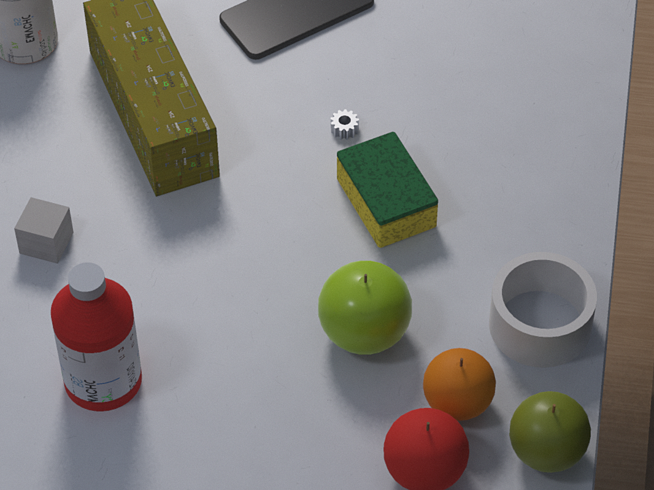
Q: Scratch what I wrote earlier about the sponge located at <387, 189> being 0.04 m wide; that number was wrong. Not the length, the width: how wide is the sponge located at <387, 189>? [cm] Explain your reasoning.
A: Distance ~ 189.3 cm
Edges: (355, 208), (418, 169)
Size in pixels = sqrt((418 - 355)**2 + (208 - 169)**2) = 74 px
Focal length ~ 2030 px
True size = distance * size in pixels / focal length = 189.3 * 74 / 2030 = 6.9 cm
